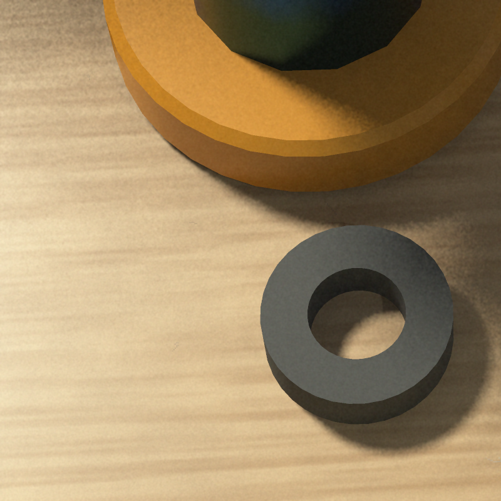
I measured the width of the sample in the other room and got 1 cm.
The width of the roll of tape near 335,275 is 6 cm.
